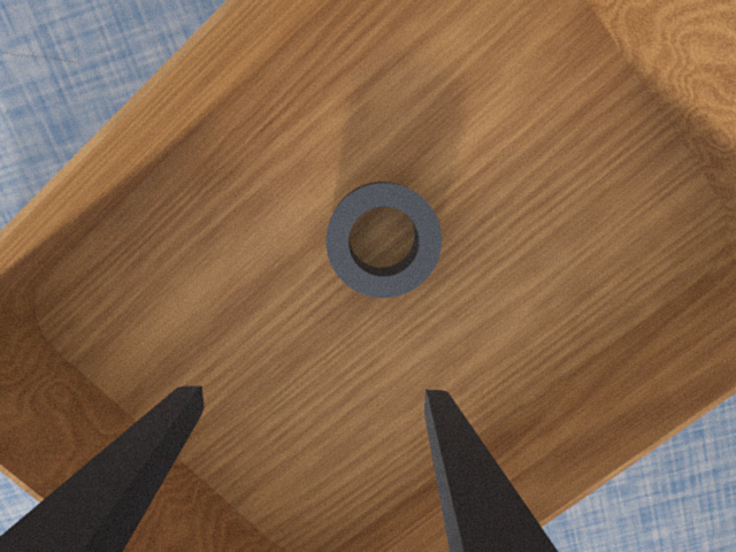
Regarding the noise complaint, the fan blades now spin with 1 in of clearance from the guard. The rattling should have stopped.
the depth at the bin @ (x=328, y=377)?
The range from the camera to the bin @ (x=328, y=377) is 9.6 in.
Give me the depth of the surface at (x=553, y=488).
Relative to the camera, the surface at (x=553, y=488) sits at a depth of 7.8 in.
